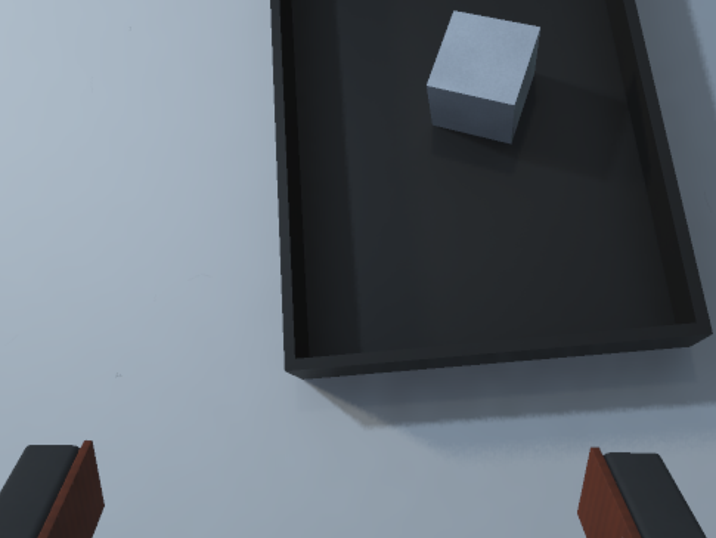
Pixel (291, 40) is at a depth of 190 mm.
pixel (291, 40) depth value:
190 mm.
